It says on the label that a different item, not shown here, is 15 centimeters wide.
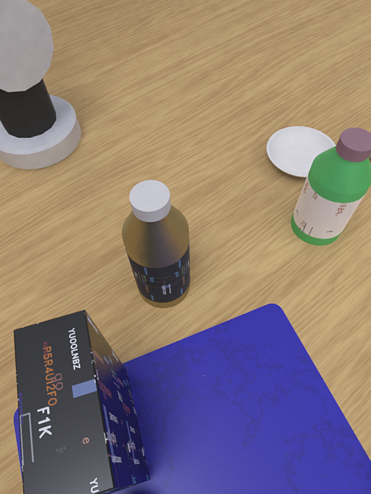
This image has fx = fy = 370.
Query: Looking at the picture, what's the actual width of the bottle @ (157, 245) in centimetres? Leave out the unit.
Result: 5.3
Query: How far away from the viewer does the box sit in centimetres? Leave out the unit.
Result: 18.8
